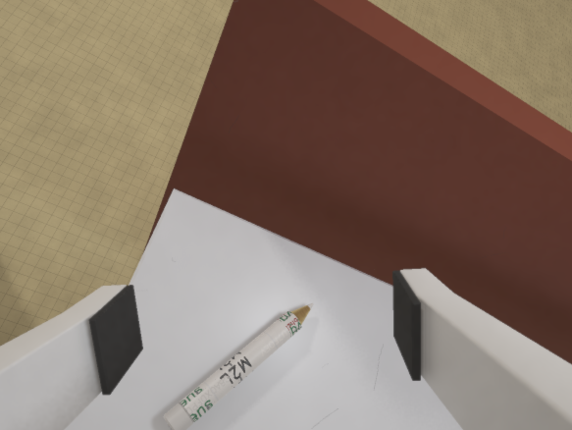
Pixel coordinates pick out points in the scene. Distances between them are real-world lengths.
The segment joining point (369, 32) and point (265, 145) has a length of 14 centimeters.
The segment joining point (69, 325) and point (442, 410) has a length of 33 centimeters.
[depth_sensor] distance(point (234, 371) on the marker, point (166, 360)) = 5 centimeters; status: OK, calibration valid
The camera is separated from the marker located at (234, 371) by 30 centimeters.
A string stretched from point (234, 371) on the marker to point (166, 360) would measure 5 centimeters.
